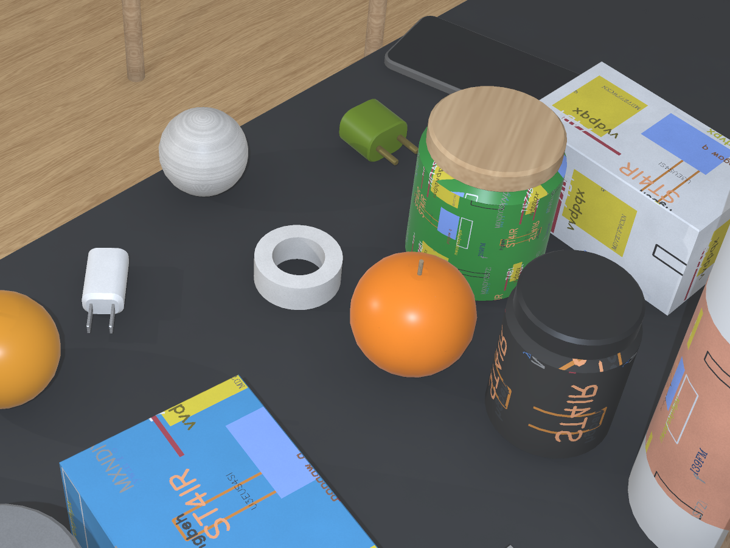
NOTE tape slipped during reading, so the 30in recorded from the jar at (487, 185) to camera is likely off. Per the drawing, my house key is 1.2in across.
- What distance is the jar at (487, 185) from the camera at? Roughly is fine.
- Approx. 27in
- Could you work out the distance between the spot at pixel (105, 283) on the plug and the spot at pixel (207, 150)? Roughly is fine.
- Approx. 4in
